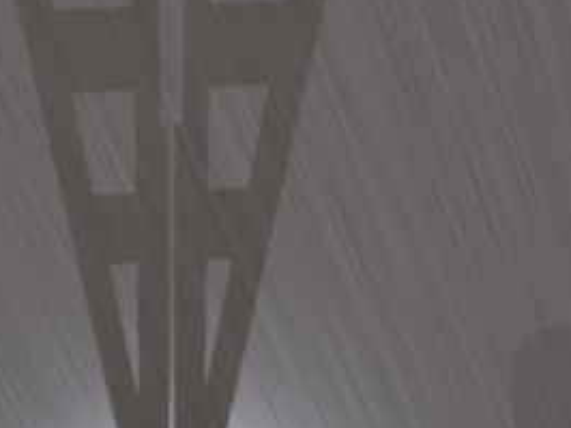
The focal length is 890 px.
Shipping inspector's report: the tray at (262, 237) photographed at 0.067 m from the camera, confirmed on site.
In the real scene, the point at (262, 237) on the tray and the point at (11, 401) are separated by 0.024 m, point to point.
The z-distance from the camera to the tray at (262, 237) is 0.067 m.
